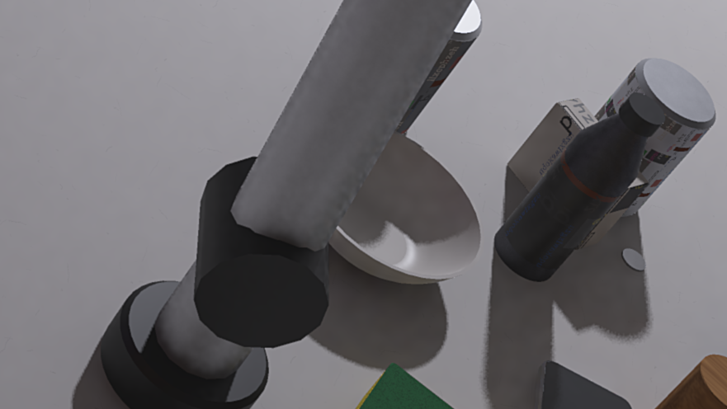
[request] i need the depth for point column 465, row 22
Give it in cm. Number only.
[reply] 143.6
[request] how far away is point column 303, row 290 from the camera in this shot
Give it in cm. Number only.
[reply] 110.5
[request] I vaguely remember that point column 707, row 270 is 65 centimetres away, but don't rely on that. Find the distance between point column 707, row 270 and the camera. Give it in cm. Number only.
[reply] 159
